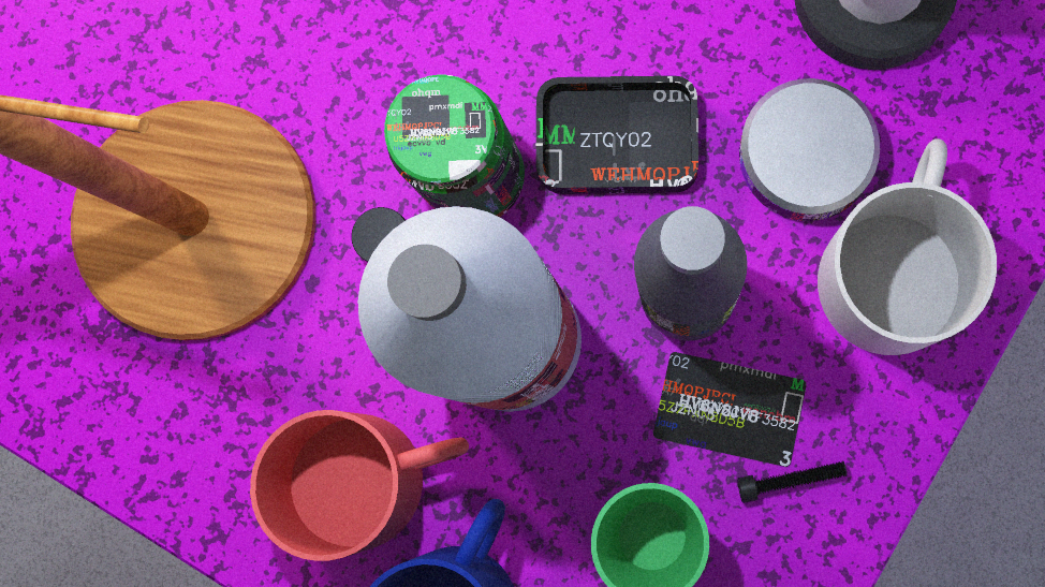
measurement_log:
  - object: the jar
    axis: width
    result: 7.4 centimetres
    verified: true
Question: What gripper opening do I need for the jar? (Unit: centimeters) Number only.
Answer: 7.4

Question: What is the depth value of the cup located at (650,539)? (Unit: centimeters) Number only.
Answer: 99.6

